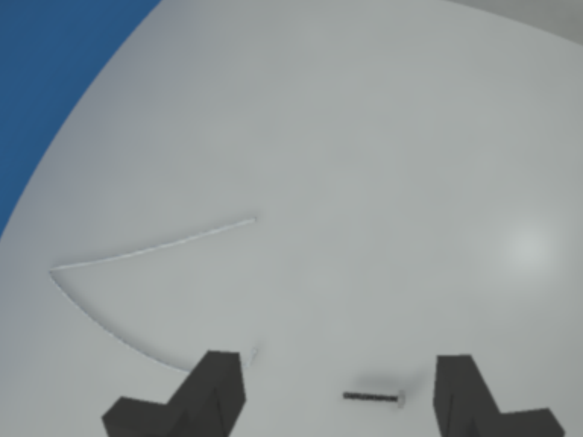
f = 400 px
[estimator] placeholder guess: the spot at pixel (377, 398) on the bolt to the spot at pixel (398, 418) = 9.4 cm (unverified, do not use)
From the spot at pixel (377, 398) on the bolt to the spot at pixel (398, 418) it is 2 cm.
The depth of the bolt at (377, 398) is 22 cm.
